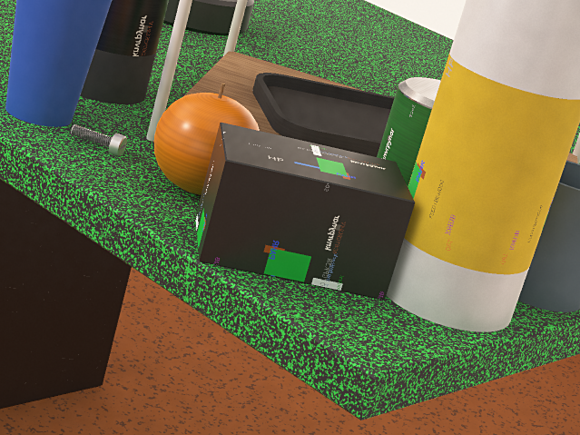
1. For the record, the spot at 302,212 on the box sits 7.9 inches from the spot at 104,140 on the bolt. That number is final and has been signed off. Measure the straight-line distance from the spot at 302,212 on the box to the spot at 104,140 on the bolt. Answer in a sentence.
The Euclidean distance from the spot at 302,212 on the box to the spot at 104,140 on the bolt measures 7.9 inches.
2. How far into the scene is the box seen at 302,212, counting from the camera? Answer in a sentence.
The depth of the box seen at 302,212 is 34.8 inches.
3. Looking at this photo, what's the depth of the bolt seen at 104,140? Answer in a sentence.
The camera is separated from the bolt seen at 104,140 by 40.3 inches.
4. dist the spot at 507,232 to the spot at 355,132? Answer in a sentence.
From the spot at 507,232 to the spot at 355,132 it is 12.7 inches.
